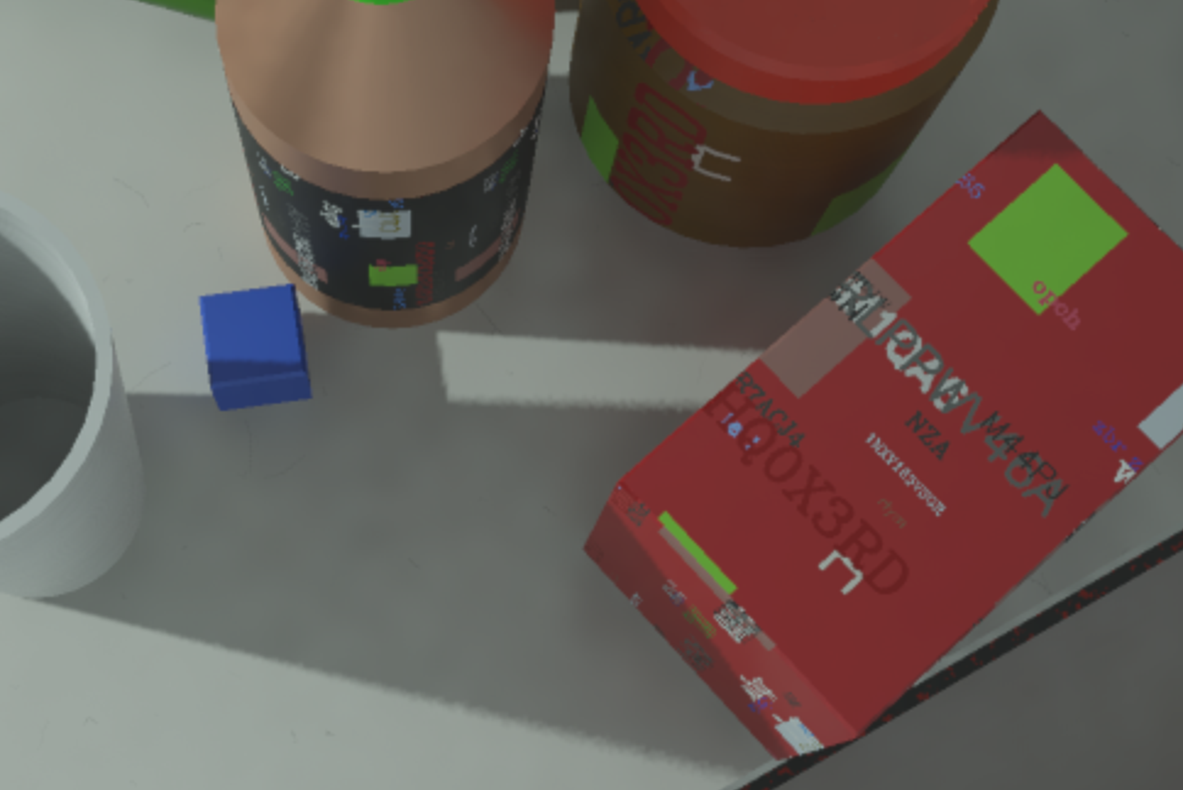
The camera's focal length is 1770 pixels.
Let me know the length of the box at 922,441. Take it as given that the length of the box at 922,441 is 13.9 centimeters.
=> 13.9 centimeters
